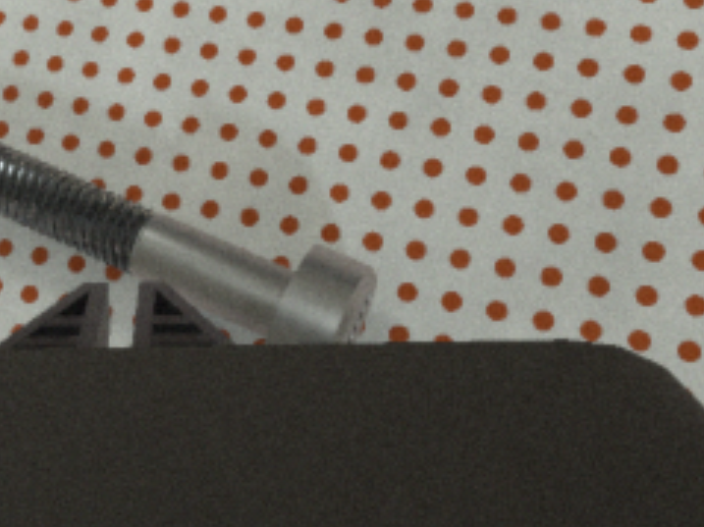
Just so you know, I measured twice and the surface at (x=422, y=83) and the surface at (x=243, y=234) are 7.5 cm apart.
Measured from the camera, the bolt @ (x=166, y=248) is 29.9 cm away.
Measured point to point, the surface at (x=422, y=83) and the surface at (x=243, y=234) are 7.5 cm apart.
